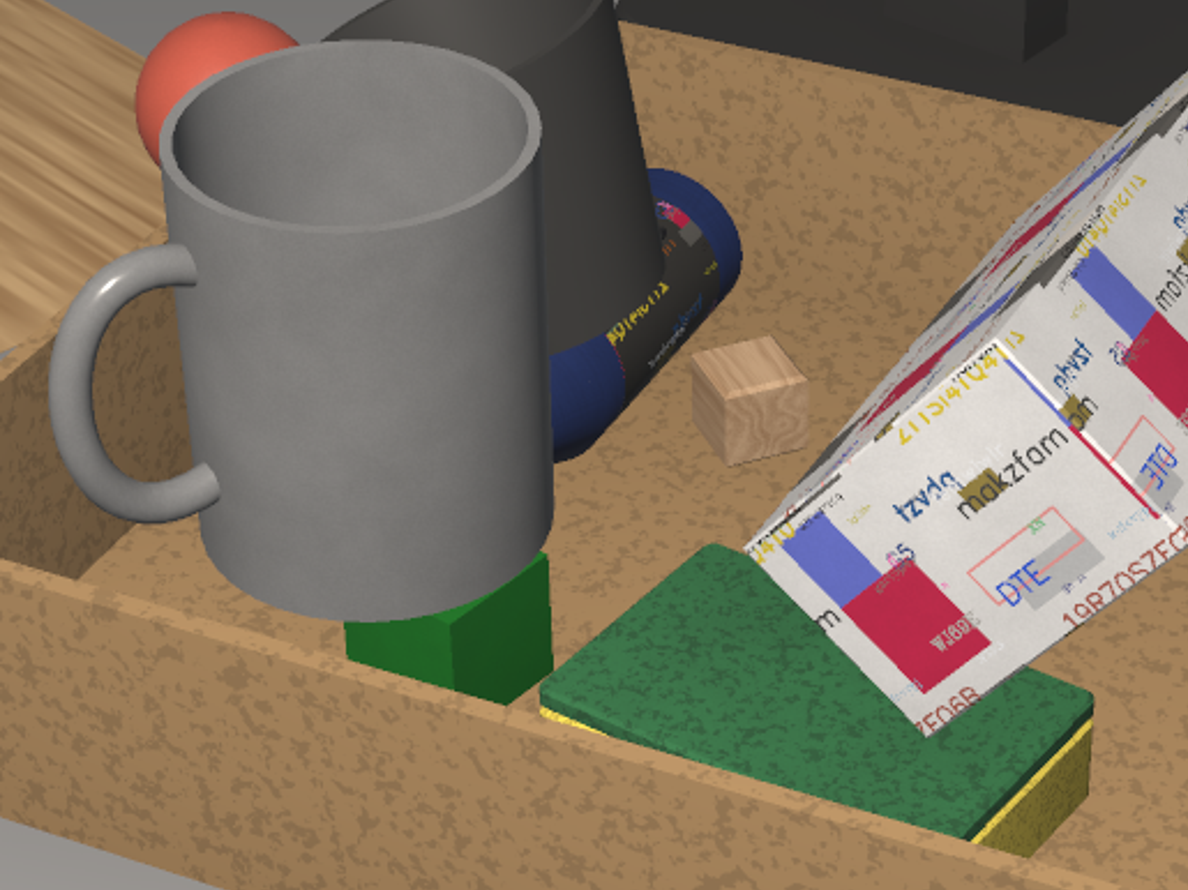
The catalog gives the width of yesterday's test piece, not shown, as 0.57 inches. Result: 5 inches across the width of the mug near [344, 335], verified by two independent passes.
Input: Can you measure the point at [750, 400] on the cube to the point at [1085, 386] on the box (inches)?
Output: 9 inches
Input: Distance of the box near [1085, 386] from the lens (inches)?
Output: 33 inches
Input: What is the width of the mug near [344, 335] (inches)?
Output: 5 inches
